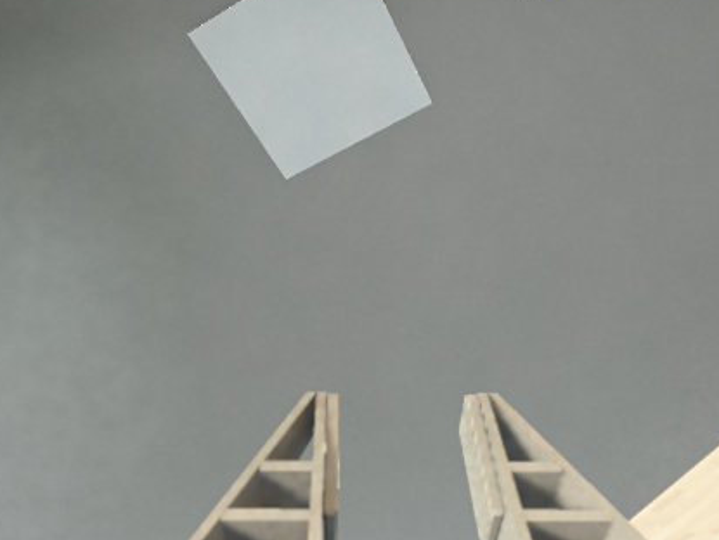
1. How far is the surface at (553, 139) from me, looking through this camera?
34.1 centimetres from the camera.
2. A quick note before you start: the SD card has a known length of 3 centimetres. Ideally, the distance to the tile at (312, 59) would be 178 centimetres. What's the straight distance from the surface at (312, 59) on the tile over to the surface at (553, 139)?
Roughly 13.6 centimetres.
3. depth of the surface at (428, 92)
Maybe 32.3 centimetres.
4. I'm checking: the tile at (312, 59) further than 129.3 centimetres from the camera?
No.
